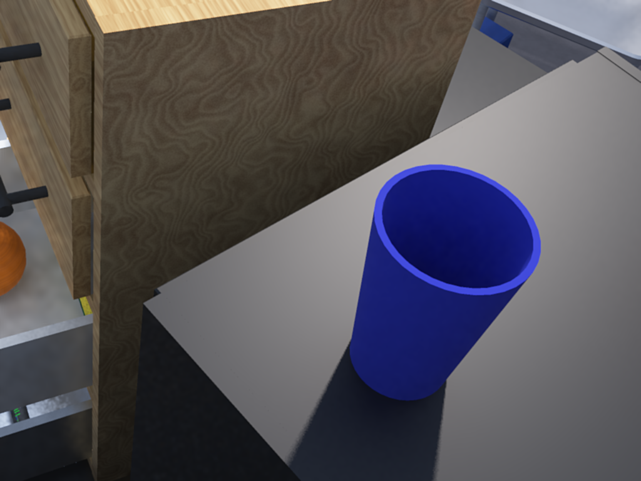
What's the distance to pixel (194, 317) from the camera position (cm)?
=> 41.5
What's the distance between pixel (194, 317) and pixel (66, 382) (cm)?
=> 33.3
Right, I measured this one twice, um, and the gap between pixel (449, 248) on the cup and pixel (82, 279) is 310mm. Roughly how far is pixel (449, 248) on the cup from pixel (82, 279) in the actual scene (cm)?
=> 31
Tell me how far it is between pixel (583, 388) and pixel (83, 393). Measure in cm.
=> 55.3
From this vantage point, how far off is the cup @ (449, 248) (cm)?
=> 40.5
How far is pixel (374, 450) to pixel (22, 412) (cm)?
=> 52.1
